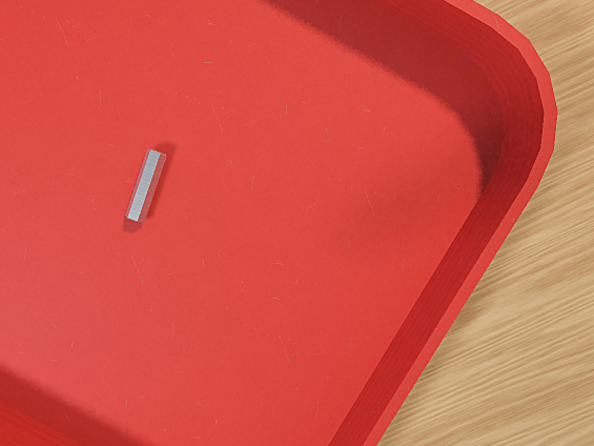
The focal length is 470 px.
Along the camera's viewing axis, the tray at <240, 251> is 20.2 cm out.
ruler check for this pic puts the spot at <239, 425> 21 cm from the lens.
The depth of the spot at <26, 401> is 20 cm.
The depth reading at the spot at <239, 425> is 21 cm.
